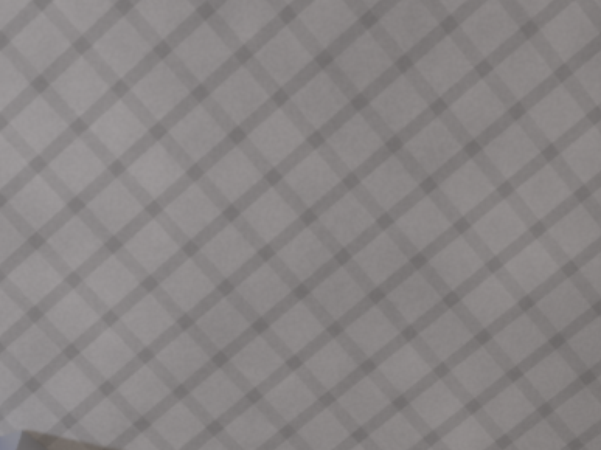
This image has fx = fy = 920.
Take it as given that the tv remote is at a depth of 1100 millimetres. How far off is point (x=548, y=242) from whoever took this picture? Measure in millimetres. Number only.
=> 219
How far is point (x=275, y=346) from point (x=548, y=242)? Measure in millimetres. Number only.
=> 66
